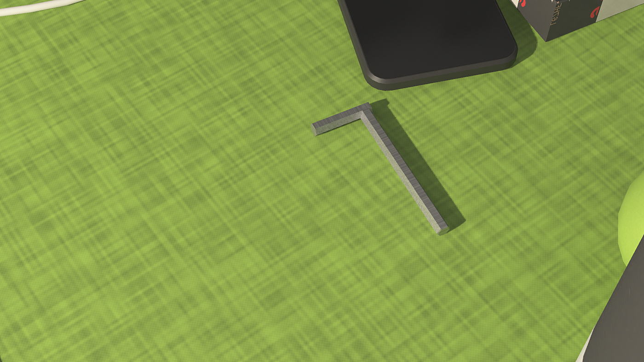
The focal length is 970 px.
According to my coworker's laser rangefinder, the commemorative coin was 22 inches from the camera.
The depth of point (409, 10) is 19 inches.
